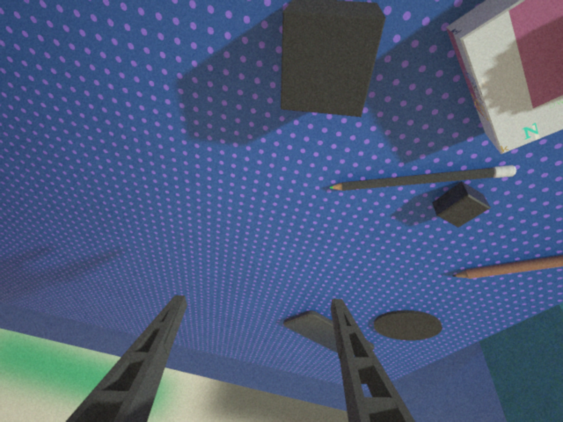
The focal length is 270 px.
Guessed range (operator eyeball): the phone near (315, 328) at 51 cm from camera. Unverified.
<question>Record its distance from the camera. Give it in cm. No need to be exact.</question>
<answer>41 cm</answer>
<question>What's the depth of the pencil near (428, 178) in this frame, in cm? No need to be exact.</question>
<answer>20 cm</answer>
